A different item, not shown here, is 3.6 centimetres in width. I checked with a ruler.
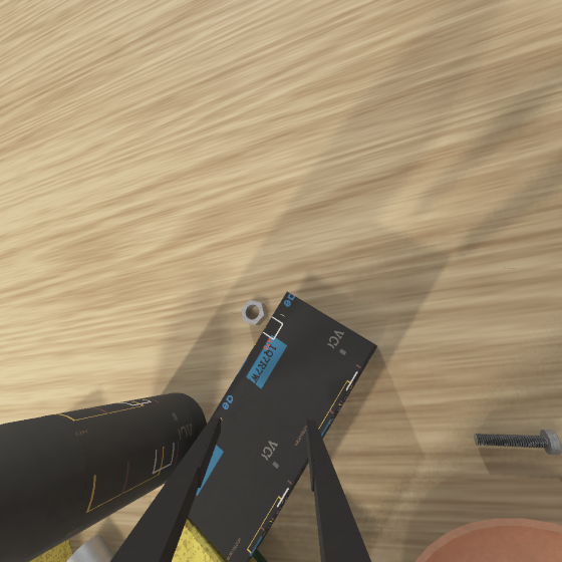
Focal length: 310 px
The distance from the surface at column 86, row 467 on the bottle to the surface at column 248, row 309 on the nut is 12.5 centimetres.
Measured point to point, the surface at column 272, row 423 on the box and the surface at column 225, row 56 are 32 centimetres apart.
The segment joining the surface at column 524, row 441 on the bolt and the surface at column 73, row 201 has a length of 40.7 centimetres.
